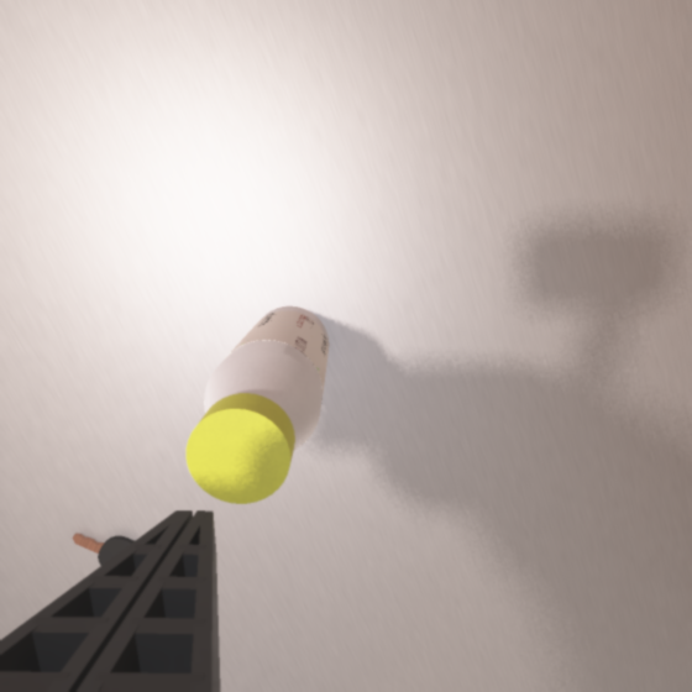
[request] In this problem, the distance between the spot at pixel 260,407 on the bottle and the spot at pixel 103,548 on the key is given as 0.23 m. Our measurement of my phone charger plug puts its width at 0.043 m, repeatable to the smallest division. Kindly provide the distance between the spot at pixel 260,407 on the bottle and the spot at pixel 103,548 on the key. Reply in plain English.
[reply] 0.23 m
